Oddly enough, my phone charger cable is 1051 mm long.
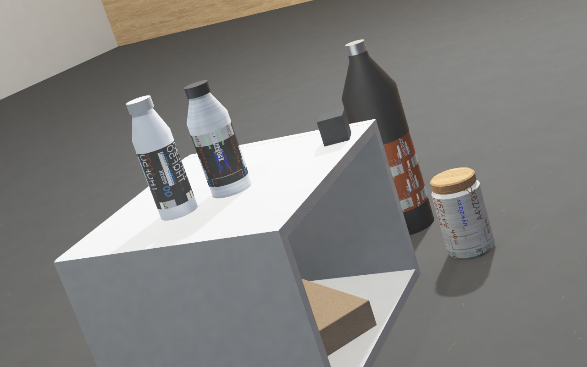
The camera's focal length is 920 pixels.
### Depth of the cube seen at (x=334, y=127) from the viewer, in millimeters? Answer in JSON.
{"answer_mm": 1190}

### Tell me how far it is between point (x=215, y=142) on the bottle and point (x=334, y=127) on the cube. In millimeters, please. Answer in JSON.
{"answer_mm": 172}

